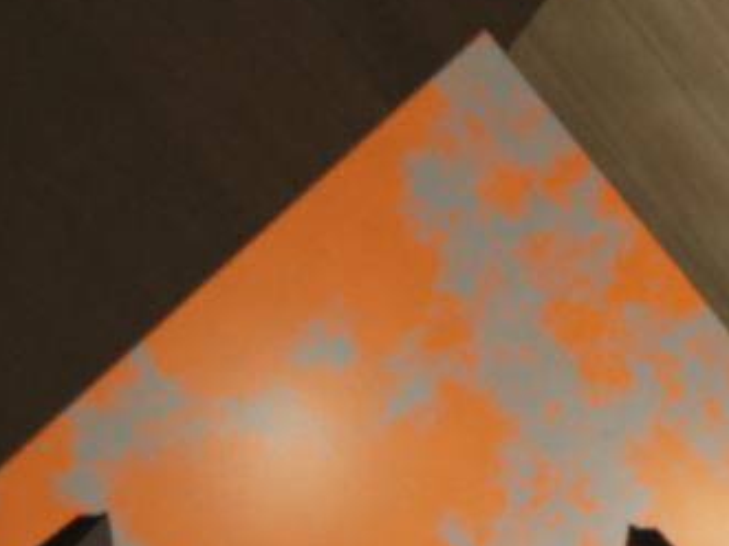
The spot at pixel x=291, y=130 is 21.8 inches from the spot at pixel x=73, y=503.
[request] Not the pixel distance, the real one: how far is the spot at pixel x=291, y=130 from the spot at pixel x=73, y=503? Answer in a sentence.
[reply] Measured in 3D, the distance from the spot at pixel x=291, y=130 to the spot at pixel x=73, y=503 is 21.8 inches.
